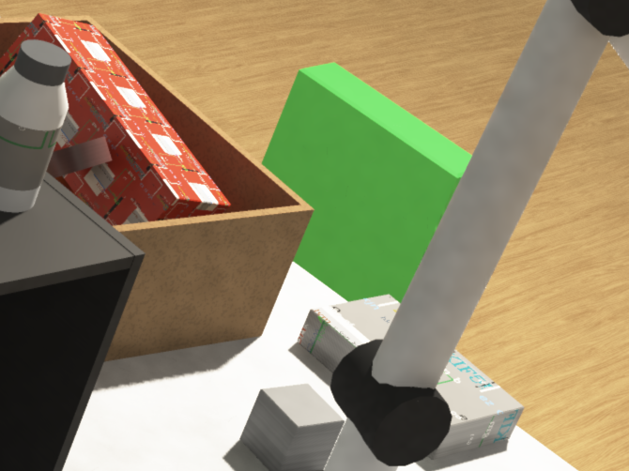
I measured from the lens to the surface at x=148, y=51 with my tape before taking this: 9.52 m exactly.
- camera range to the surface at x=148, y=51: 9.52 m
